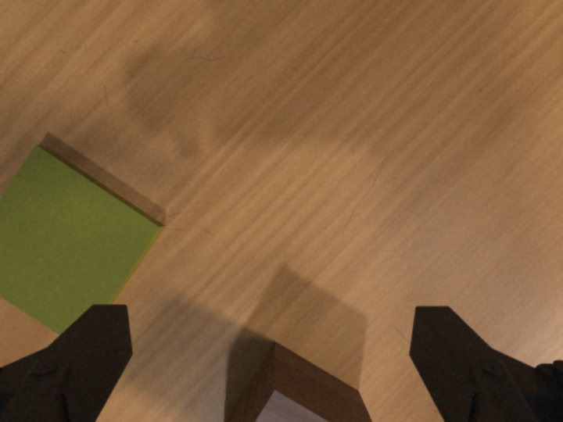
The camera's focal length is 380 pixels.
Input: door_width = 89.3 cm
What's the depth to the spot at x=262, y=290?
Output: 19 cm
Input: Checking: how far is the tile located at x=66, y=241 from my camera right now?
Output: 17.8 cm
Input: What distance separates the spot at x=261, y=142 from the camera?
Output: 18.9 cm
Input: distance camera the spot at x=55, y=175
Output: 17.7 cm
